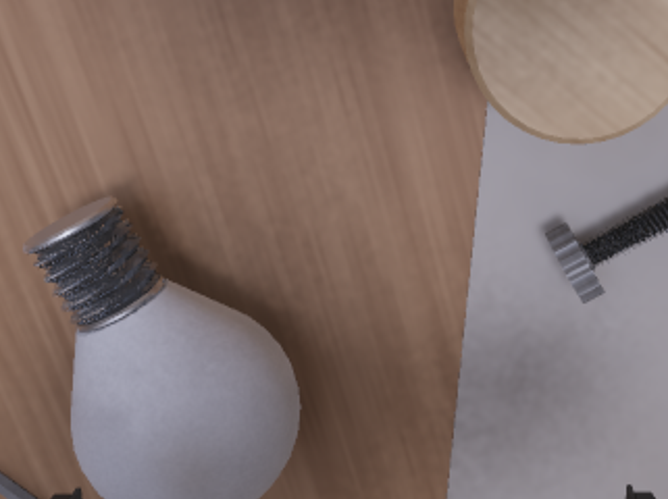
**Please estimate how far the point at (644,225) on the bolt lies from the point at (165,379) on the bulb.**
0.084 meters

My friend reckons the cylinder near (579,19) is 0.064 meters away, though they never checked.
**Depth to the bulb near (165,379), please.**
0.145 meters

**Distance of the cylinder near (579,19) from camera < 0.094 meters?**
no

